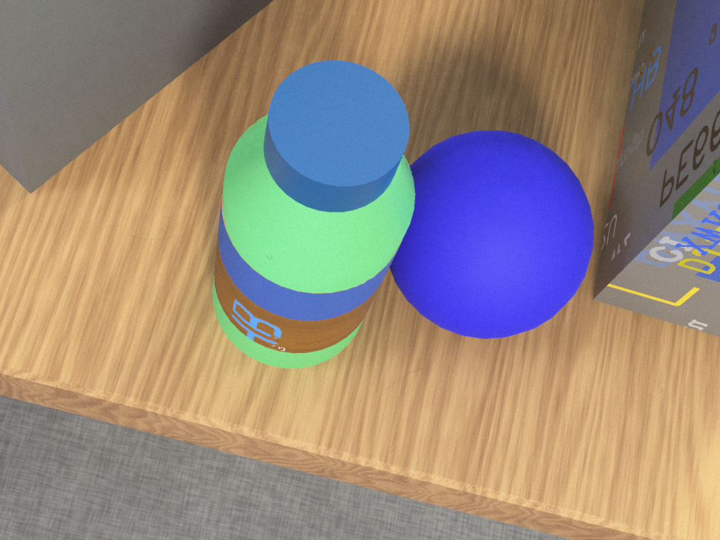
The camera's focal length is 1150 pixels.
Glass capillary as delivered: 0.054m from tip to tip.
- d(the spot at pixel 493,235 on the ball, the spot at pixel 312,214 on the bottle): 0.062m
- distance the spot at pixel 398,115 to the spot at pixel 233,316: 0.091m
